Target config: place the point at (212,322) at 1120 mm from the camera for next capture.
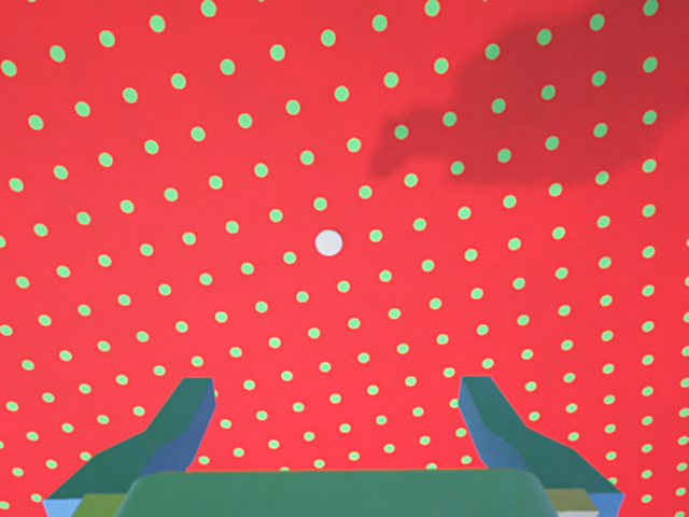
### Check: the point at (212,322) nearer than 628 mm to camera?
Yes

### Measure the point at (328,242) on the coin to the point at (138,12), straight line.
About 182 mm

